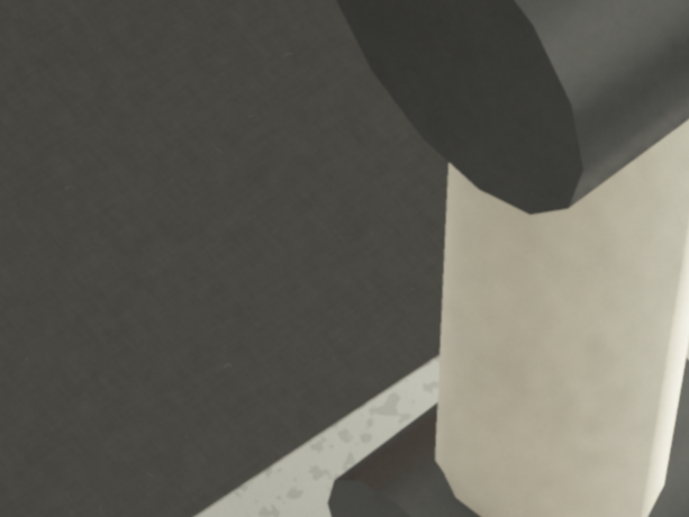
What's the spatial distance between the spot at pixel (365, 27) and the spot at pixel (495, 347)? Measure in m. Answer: 0.147 m
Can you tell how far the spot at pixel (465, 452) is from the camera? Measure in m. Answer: 1.074 m
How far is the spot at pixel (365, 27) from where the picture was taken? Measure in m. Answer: 0.896 m
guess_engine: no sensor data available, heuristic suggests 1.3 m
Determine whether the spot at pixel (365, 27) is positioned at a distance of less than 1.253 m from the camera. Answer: yes
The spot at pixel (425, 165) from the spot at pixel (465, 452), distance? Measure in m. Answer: 1.379 m
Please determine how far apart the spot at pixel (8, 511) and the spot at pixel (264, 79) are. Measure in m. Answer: 0.414 m
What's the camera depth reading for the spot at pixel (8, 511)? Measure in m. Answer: 2.292 m
